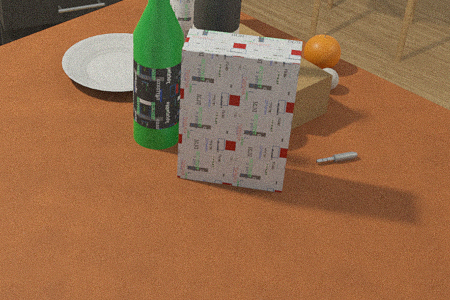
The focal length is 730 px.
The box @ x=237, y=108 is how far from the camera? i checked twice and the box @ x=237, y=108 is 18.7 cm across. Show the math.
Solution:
True span: about 18.7 cm (from the question)
Endpoints: (180, 103), (292, 117)
Apparent span = sqrt((292 - 180)^2 + (117 - 103)^2) = 113 px
Depth = focal length * true span / apparent span = 730 * 18.7 / 113 = 120.8 cm
